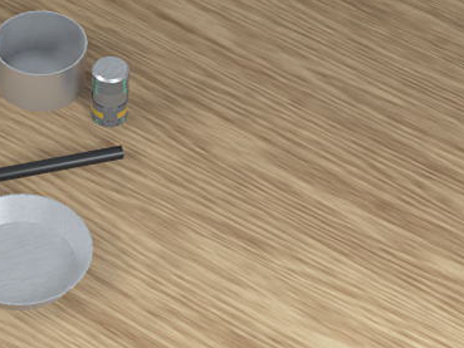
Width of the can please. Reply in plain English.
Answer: The true width of the can is 0.06 m.
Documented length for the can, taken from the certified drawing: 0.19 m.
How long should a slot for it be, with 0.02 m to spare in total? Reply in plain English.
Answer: It works out to 0.21 m.
